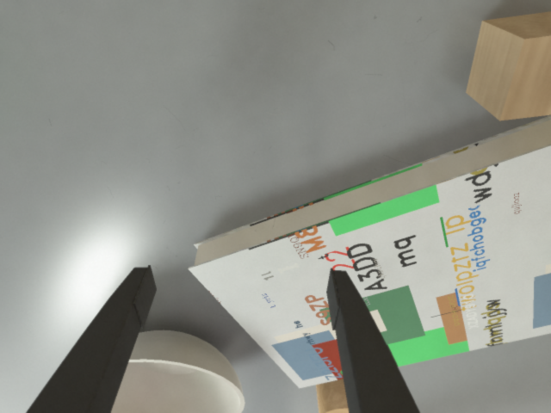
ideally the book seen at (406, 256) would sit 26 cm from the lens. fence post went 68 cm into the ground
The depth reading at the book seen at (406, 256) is 17 cm.
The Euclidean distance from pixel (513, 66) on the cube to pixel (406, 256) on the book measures 10 cm.
